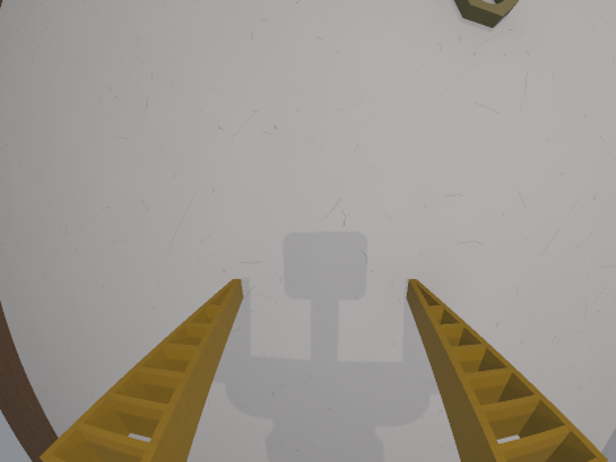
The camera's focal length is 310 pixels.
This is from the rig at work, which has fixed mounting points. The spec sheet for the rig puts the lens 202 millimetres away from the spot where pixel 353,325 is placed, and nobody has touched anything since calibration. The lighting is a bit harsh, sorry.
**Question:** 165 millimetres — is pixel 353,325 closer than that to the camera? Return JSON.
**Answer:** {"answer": false}

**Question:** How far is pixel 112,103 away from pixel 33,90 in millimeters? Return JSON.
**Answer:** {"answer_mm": 158}

